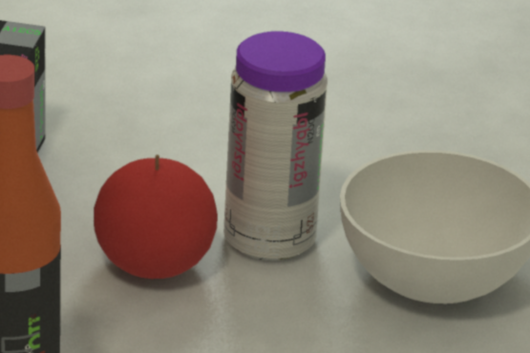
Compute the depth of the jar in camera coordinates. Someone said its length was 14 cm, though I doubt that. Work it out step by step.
Real size ≈ 15.1 cm
Edge pixels: (268, 260), (282, 31)
Size in pixels = √((282 - 268)² + (260 - 31)²) = 229 px
Focal length ≈ 2450 px
Distance = focal length × real size / size in pixels = 2450 × 15.1 / 229 = 161.6 cm
